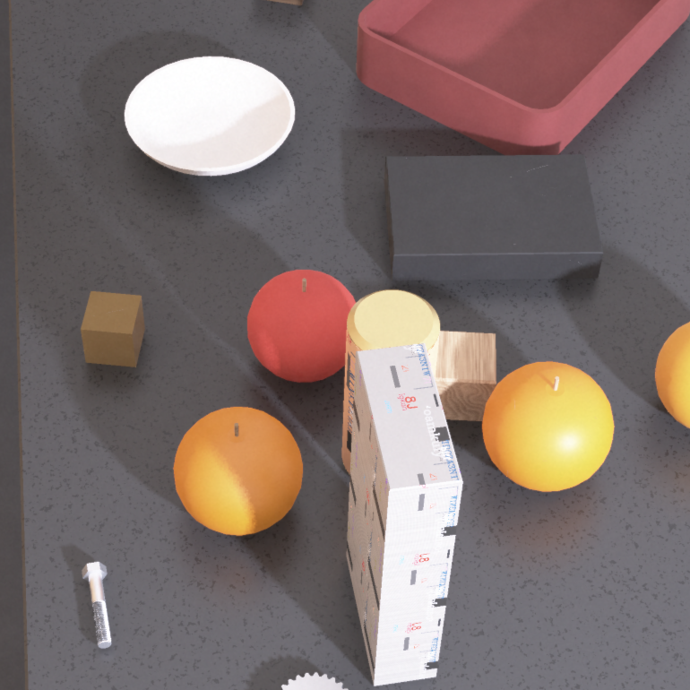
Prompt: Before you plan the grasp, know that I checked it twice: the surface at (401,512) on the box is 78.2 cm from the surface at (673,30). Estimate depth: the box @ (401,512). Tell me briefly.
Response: It's 95.3 cm away.

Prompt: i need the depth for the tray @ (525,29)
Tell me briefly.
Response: That's 156.3 cm.

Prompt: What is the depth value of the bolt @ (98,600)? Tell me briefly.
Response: The camera is 113.6 cm from the bolt @ (98,600).

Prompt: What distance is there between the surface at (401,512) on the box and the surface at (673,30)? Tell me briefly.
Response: No need to estimate: it's 78.2 cm.

